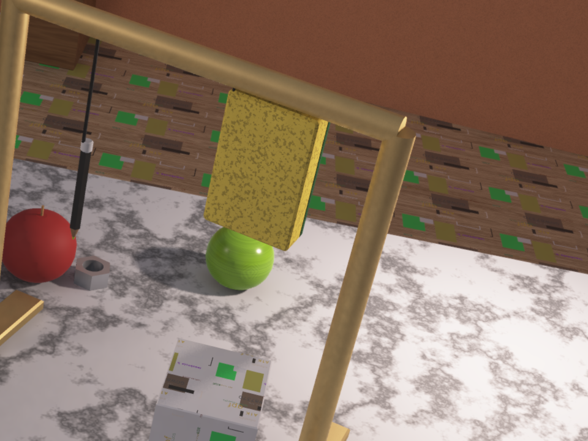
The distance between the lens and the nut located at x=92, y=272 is 115.7 centimeters.
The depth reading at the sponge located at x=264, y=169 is 87.8 centimeters.
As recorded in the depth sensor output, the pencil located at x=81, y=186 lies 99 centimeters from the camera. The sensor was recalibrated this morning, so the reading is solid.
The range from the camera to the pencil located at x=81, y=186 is 99 centimeters.
